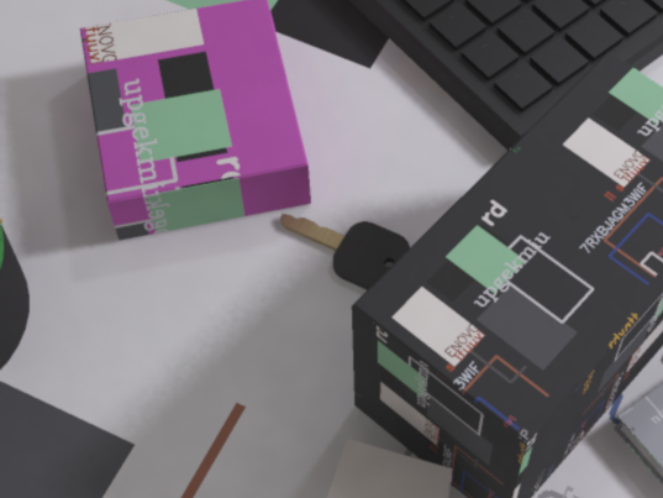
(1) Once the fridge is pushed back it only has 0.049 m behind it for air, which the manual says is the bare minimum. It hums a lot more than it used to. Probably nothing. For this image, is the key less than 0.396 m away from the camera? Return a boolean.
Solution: false
